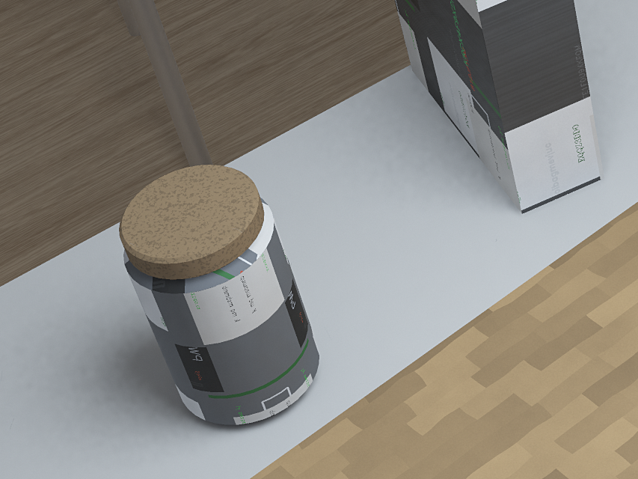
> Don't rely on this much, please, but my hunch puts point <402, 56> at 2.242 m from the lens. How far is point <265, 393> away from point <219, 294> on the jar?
about 0.077 m
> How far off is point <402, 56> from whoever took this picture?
about 2.276 m
